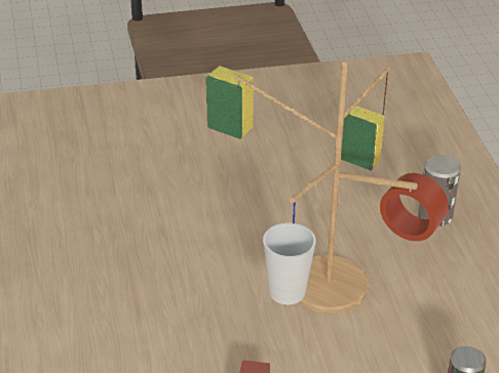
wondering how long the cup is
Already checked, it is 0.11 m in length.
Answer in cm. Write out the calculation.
Physical size ≈ 11.0 cm (given)
No estimate is needed, so the answer is 11.0 cm.
